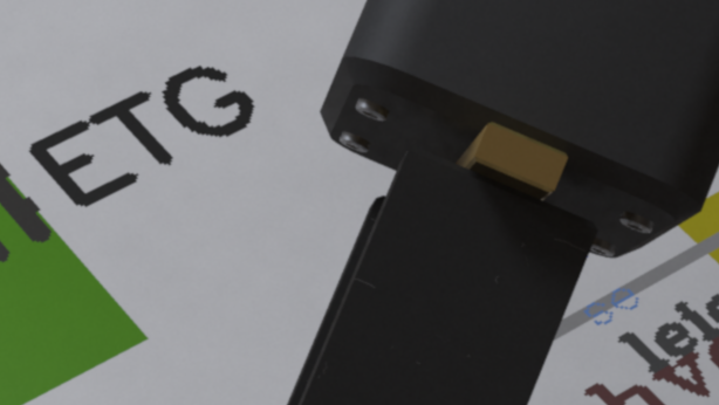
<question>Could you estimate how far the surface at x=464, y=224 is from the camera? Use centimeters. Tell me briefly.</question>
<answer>Somewhere near 41 cm.</answer>
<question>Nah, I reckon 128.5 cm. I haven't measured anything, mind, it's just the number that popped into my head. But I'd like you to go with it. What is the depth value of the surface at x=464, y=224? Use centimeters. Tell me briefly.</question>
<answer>Close to 41 cm.</answer>
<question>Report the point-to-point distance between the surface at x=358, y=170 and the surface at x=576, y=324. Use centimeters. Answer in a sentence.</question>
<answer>It comes to 6.5 cm.</answer>
